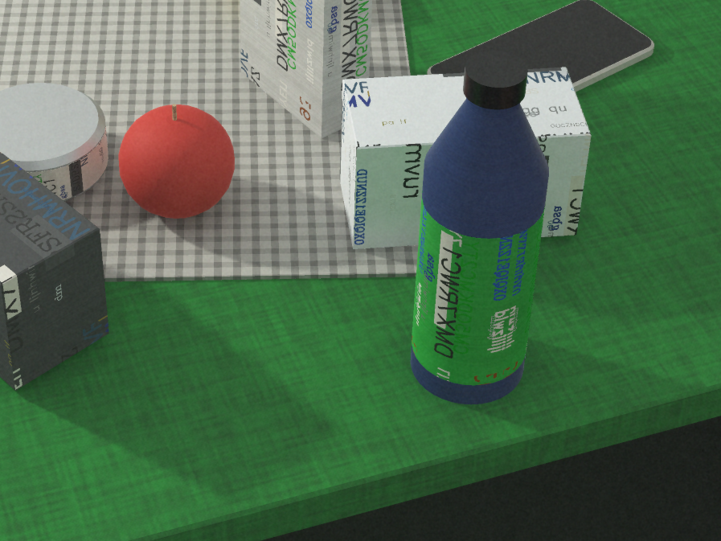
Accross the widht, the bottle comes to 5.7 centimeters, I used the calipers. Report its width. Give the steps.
True size = 5.7 cm, as given
So the width is 5.7 cm.
